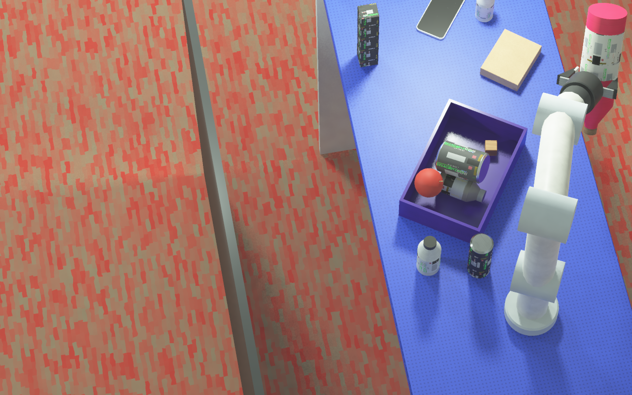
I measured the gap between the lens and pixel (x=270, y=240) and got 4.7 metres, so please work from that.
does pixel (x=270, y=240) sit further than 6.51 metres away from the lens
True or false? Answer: false
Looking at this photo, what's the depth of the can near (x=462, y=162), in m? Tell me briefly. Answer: The camera is 3.83 metres from the can near (x=462, y=162).
